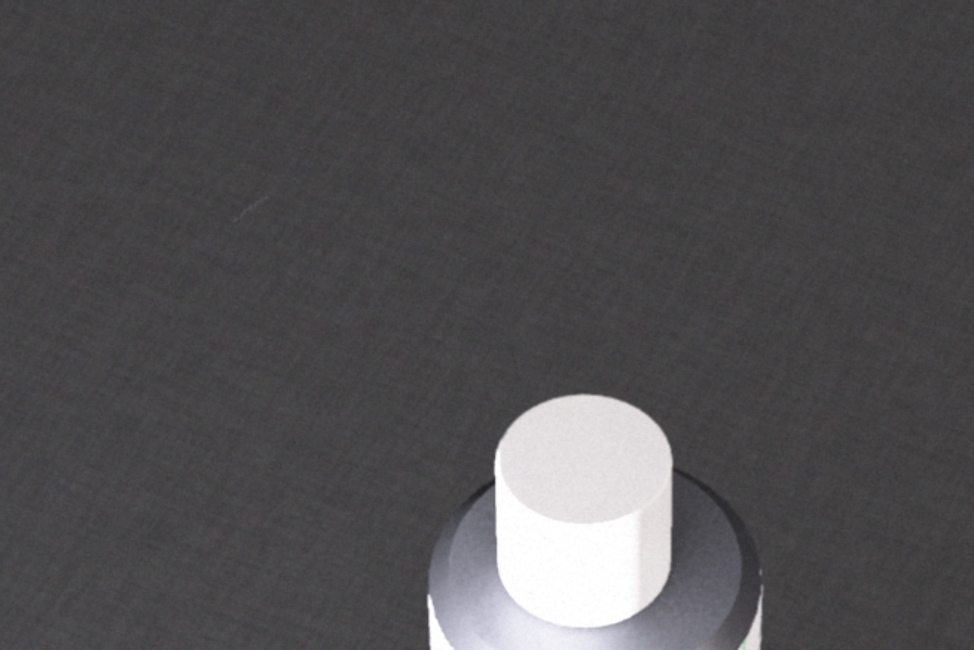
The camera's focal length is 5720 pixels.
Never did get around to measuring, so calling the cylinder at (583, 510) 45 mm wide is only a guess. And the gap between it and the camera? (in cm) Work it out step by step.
Physical size ~ 3.3 cm
Endpoints: (497, 510), (669, 510)
Apparent size = 669 - 497 = 172 px
Distance = focal length * physical size / apparent size = 5720 * 3.3 / 172 = 109.7 cm
